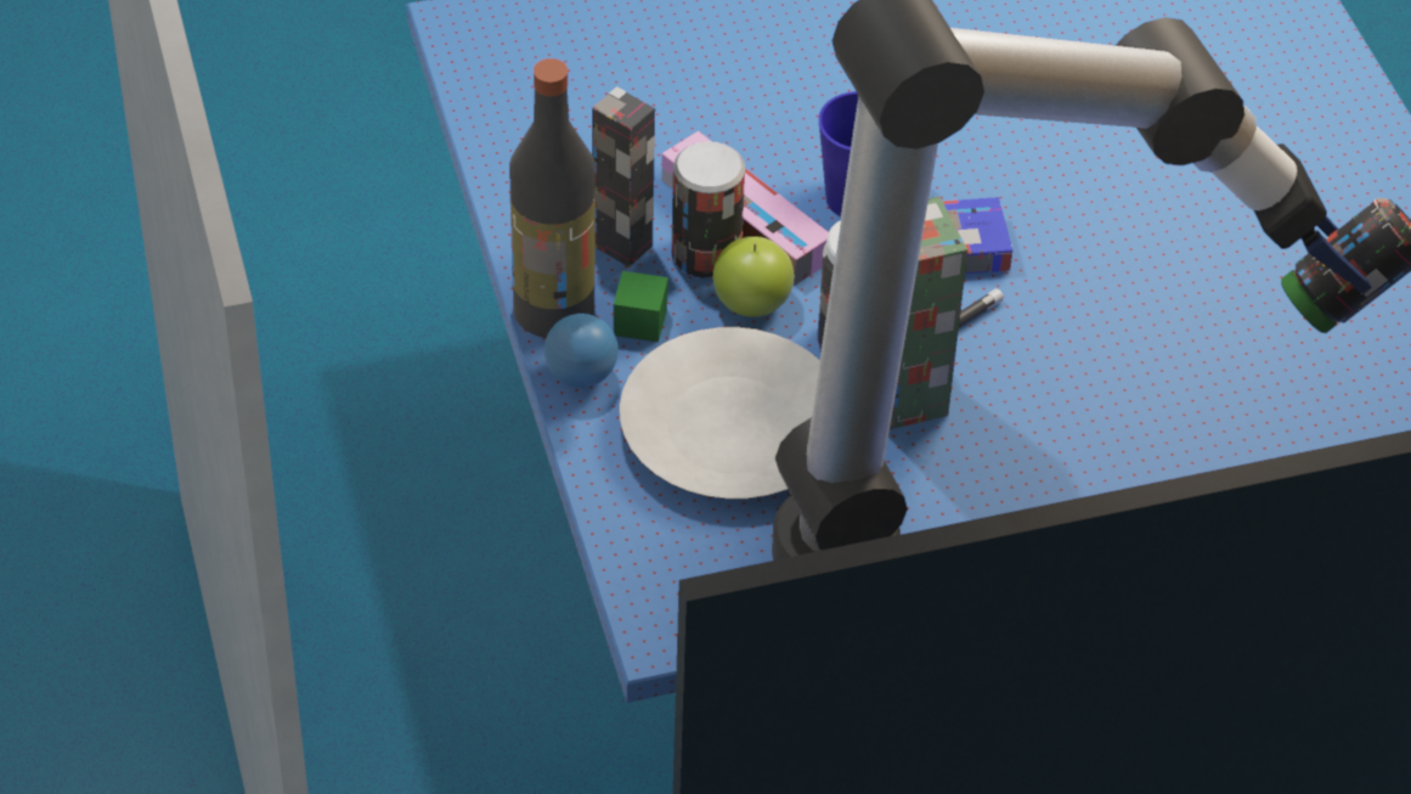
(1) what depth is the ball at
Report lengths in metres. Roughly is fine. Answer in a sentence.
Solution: Relative to the camera, the ball sits at a depth of 2.9 meters.
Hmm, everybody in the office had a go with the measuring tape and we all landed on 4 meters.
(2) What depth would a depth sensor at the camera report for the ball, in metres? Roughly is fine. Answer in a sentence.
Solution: The ball is at a depth of 4 meters.
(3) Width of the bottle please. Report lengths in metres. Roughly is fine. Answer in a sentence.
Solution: The width of the bottle is 0.1 meters.
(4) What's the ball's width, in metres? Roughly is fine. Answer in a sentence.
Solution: Measured across, the ball comes to 0.1 meters.
